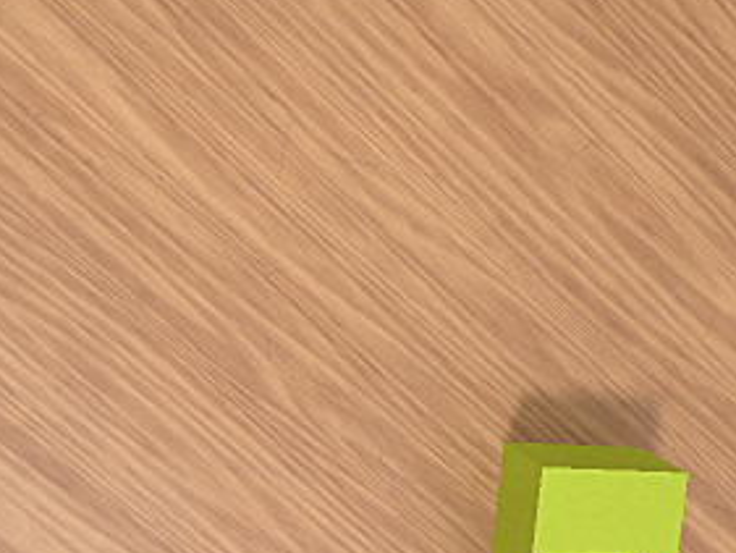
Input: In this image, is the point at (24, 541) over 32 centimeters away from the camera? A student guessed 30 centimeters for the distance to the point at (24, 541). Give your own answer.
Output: Yes.
